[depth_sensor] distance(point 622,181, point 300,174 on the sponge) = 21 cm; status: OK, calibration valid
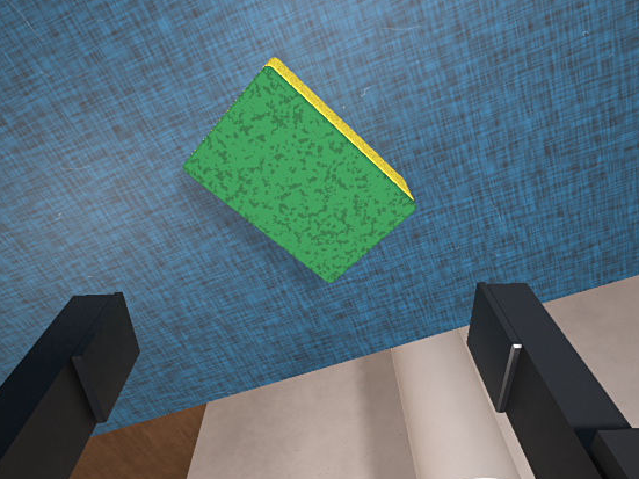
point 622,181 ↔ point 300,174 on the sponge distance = 21 cm.
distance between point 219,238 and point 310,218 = 8.3 cm.
